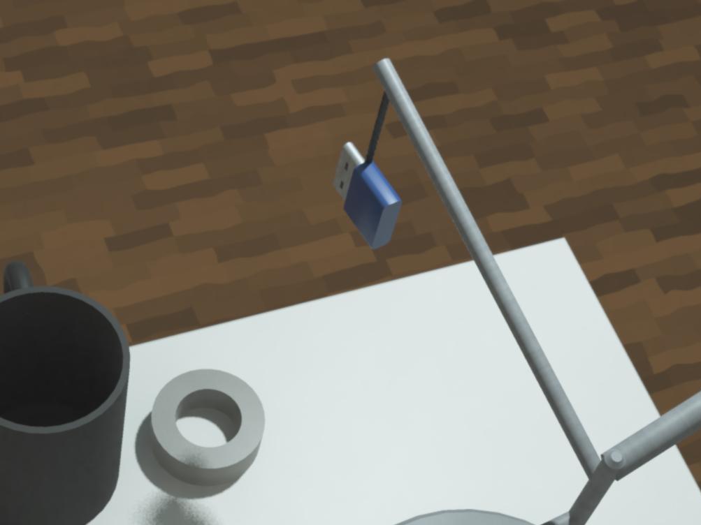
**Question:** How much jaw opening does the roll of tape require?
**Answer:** 53 millimetres

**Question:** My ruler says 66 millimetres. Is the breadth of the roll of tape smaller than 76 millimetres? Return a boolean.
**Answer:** True

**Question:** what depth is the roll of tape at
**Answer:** 949 millimetres

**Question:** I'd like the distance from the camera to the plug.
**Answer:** 810 millimetres

